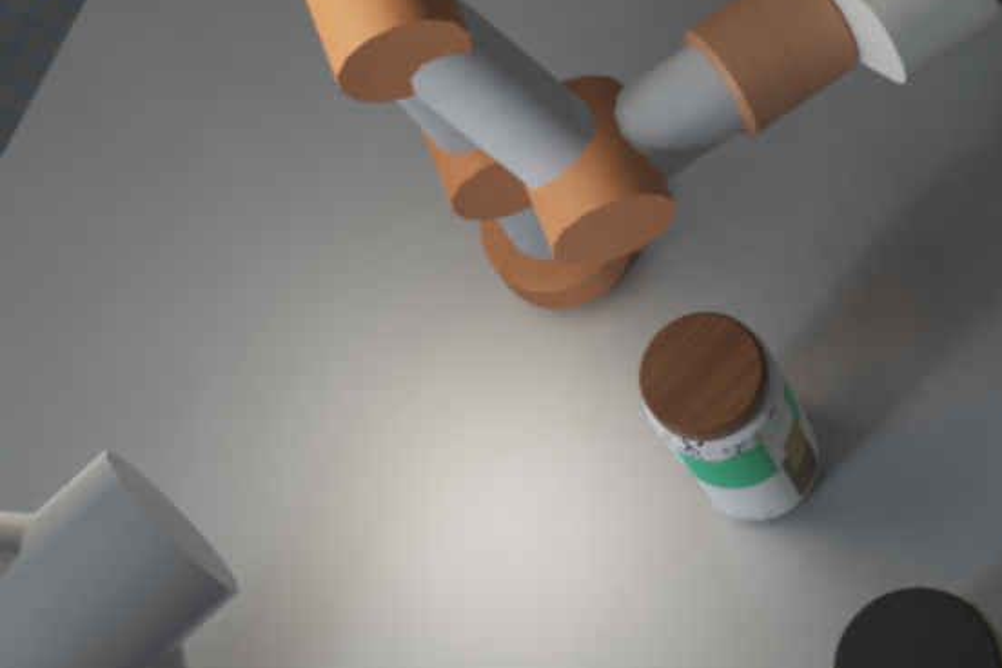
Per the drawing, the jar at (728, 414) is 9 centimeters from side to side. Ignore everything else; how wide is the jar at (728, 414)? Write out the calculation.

Actual size = 9.0 cm (as stated)
There's nothing to calculate: the width is 9.0 cm.
